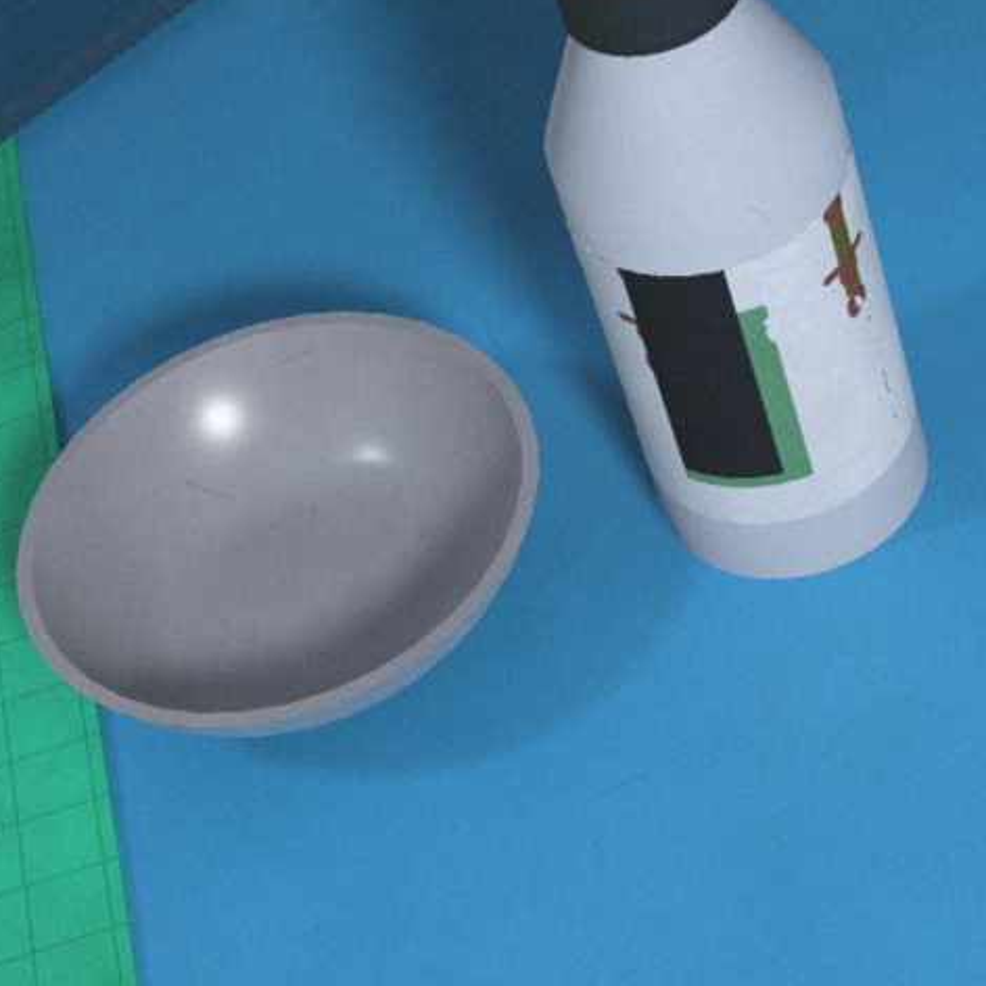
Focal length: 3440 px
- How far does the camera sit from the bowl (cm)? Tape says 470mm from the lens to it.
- 47 cm
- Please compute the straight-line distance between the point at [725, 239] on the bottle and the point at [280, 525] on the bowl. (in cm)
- approximately 9.5 cm
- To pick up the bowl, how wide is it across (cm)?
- approximately 7.1 cm
